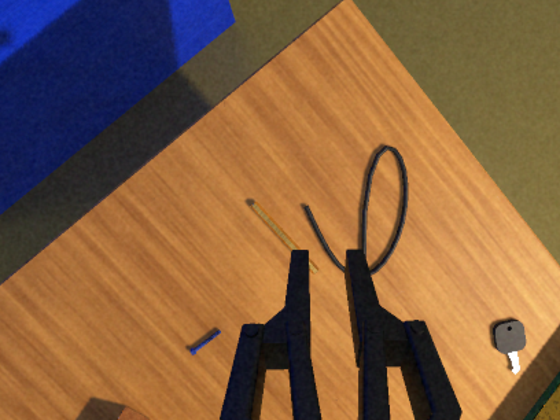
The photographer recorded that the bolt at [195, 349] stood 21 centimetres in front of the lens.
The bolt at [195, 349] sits 21 centimetres from the camera.
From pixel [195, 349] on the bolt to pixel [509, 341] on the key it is 18.5 centimetres.
